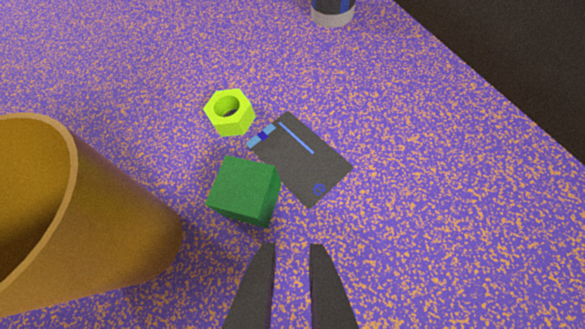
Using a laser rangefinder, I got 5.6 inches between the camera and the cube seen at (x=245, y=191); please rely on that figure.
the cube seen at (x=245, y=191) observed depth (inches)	5.6
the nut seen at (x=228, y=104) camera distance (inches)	8.1
